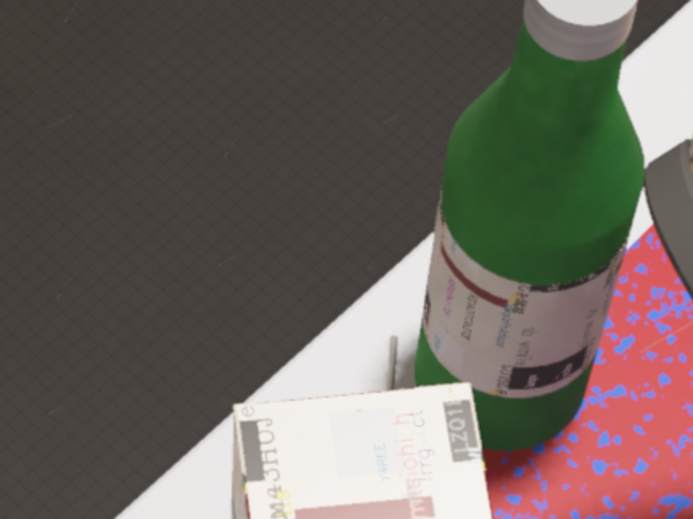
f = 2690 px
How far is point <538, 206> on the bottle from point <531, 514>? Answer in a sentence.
In the real scene, point <538, 206> on the bottle and point <531, 514> are separated by 15.6 cm, point to point.
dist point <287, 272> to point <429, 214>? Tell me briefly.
Straight-line distance, point <287, 272> to point <429, 214>: 12 cm.
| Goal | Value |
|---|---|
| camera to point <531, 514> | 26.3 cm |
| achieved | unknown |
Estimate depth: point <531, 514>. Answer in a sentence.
Relative to the camera, point <531, 514> sits at a depth of 90.9 cm.
